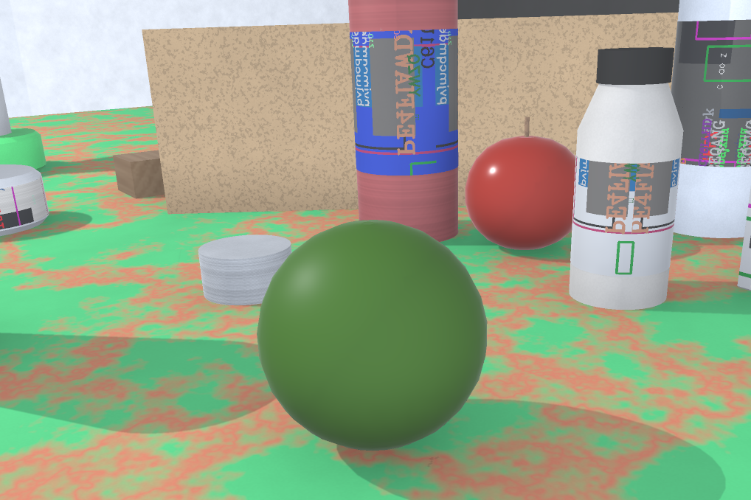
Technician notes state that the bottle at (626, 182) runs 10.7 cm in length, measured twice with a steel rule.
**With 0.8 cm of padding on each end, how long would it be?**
That comes to 12.3 cm.

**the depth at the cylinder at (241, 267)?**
That's 35.3 cm.

